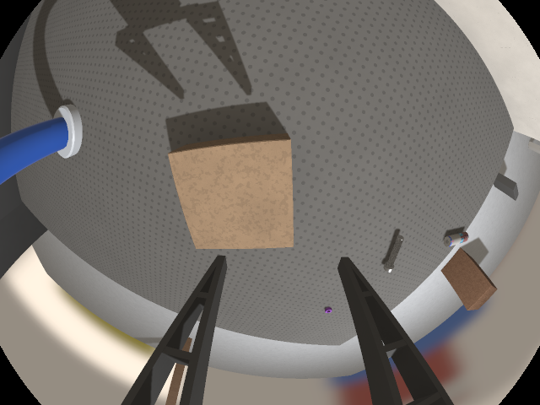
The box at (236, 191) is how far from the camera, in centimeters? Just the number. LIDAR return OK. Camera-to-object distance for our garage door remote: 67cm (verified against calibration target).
17.4
